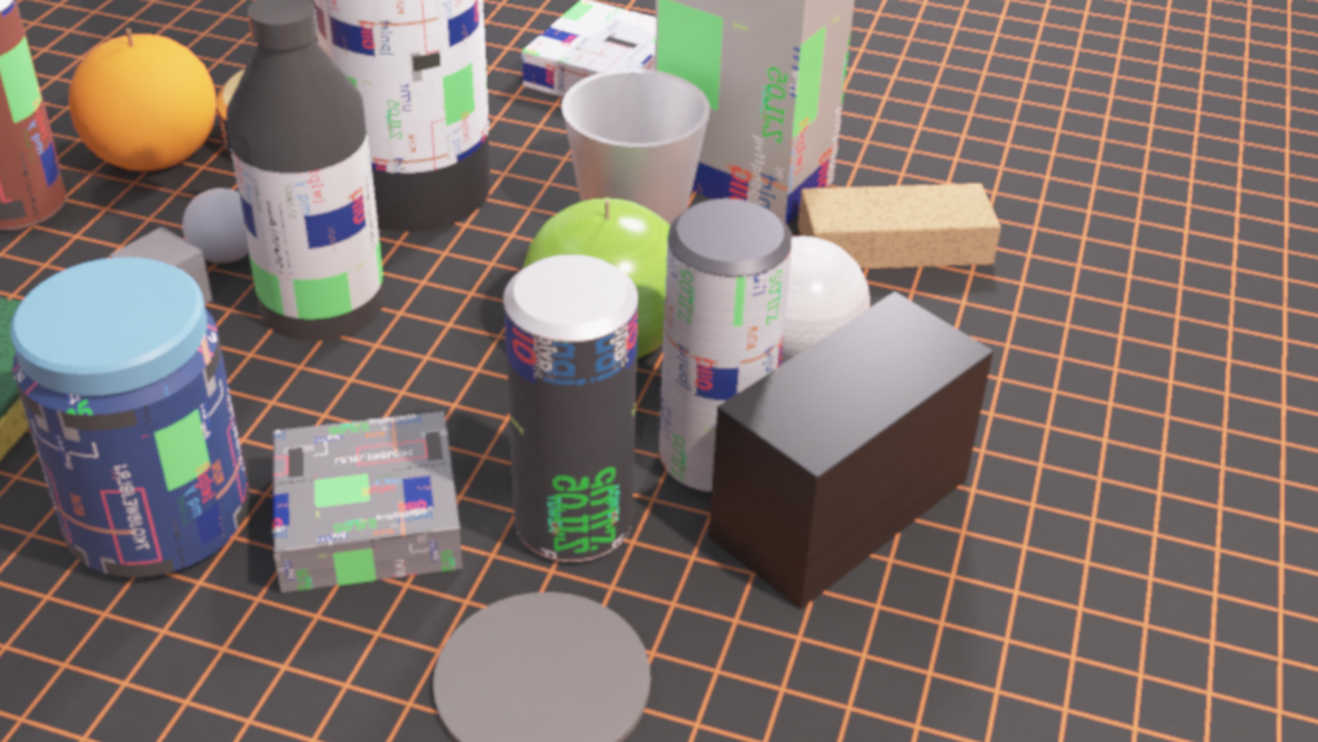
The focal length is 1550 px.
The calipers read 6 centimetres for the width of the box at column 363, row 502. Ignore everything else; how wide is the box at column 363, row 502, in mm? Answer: 60 mm
